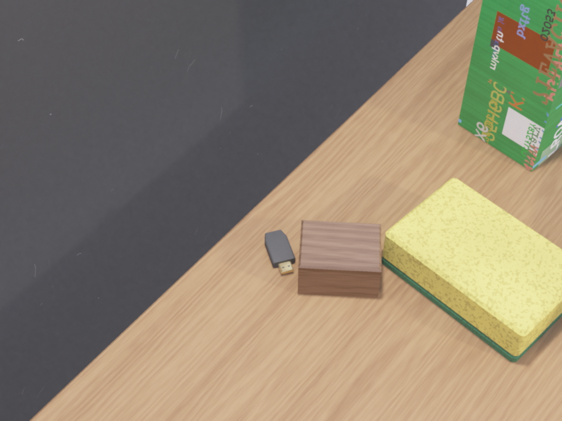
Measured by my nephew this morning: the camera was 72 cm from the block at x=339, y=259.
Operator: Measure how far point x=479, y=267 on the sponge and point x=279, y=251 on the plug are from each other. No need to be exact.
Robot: Around 16 cm
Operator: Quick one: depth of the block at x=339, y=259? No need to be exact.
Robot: 72 cm
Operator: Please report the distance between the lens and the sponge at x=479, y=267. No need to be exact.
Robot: Around 71 cm
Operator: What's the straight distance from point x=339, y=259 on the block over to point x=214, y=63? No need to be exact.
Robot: Around 29 cm
